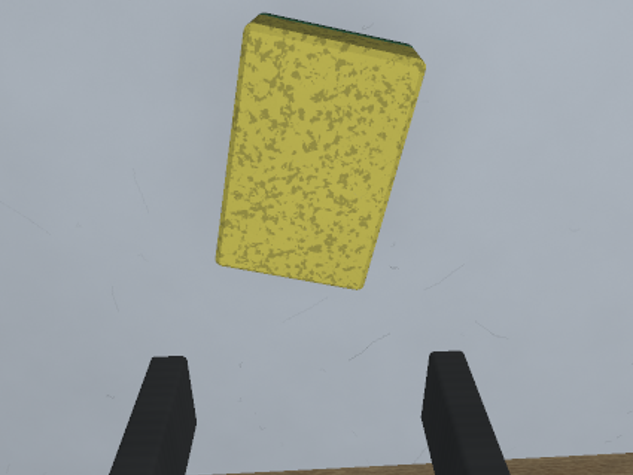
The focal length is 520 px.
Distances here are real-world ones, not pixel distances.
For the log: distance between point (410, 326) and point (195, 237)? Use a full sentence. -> Point (410, 326) and point (195, 237) are 10.8 cm apart.
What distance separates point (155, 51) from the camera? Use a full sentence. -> The depth of point (155, 51) is 19.2 cm.
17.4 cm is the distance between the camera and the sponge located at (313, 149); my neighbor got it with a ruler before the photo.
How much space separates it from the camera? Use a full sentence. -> Seen from the camera, the sponge located at (313, 149) lies at a depth of 17.4 cm.
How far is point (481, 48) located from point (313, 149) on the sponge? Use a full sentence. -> Going straight from point (313, 149) on the sponge to point (481, 48) covers 7.3 cm.
